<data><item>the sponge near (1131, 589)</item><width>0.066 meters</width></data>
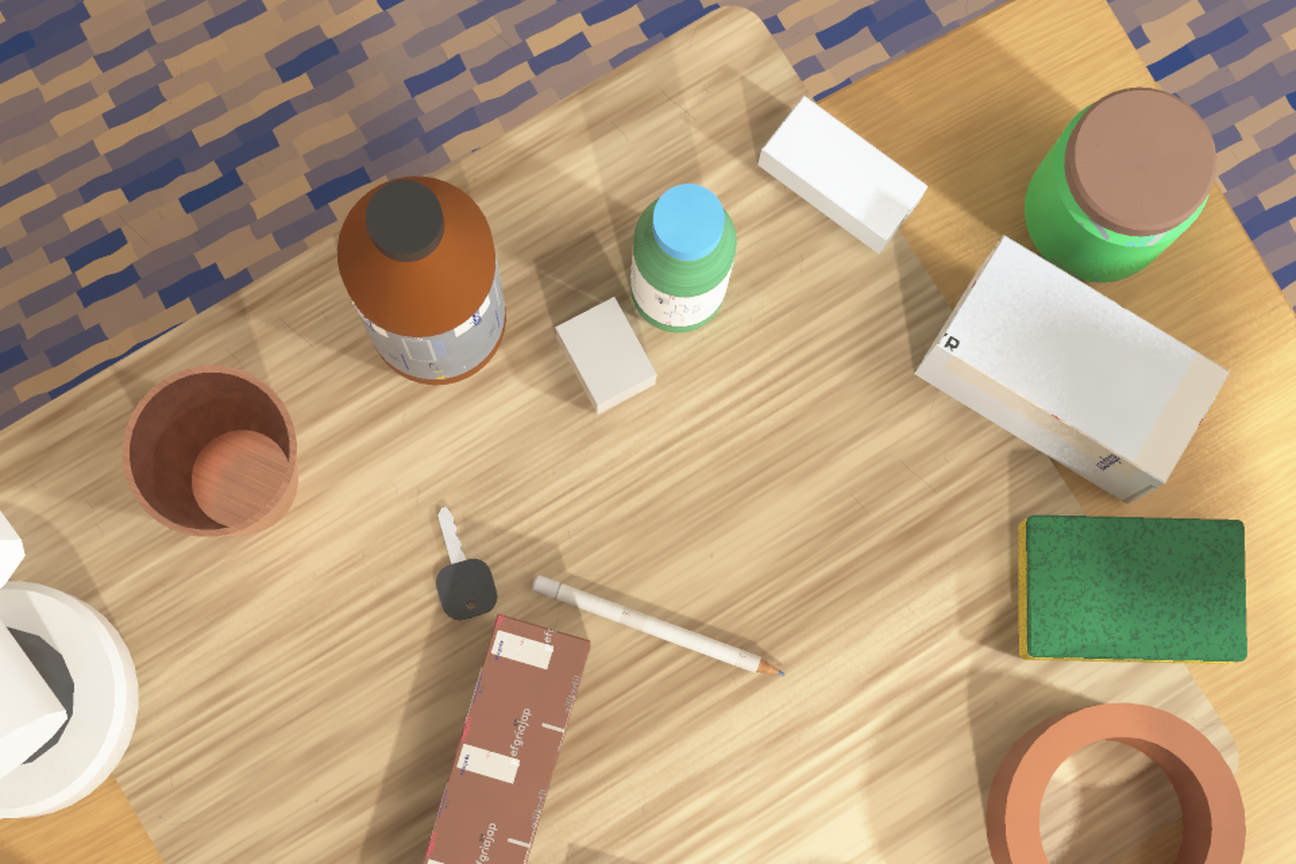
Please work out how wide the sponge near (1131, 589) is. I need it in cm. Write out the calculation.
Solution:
Real span = 6.6 cm, as given
Answer: 6.6 cm
